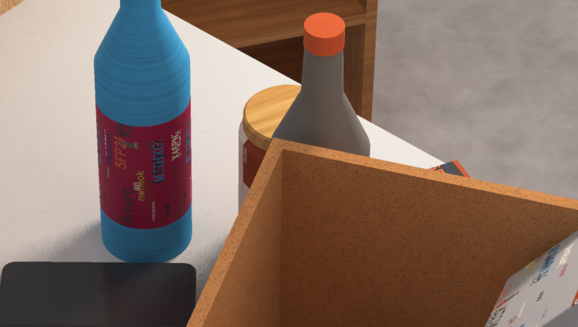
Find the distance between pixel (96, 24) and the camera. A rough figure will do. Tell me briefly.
The range from the camera to pixel (96, 24) is 2.3 m.
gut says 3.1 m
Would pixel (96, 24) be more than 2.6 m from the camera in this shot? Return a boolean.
False
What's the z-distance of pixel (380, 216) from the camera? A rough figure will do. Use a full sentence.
Seen from the camera, pixel (380, 216) lies at a depth of 1.8 m.
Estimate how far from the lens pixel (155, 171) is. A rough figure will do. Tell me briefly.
Along the camera's viewing axis, pixel (155, 171) is 1.9 m out.
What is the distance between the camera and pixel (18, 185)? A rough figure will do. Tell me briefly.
The camera depth at pixel (18, 185) is 2.1 m.
